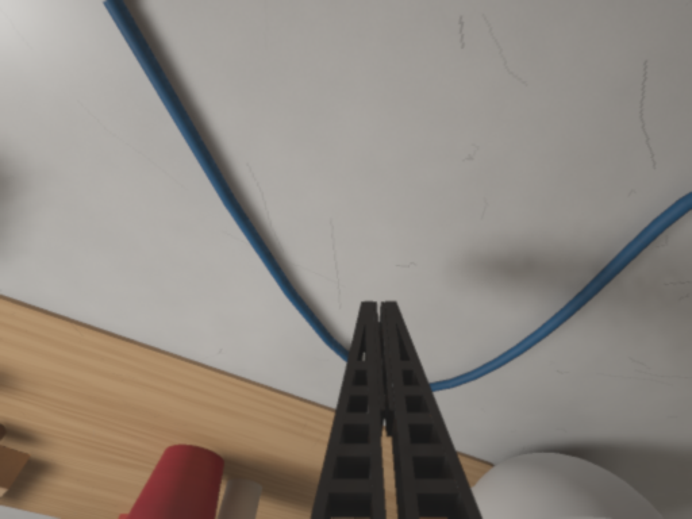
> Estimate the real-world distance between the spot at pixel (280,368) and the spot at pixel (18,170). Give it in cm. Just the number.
15.1
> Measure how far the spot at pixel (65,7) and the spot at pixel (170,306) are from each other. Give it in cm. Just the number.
12.8
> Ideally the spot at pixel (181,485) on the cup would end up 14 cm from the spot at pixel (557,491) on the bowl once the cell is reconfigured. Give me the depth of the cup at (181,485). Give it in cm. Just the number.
27.1
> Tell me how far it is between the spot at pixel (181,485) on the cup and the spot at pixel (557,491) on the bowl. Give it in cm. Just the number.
23.7
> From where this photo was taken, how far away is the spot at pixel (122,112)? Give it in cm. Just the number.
13.6
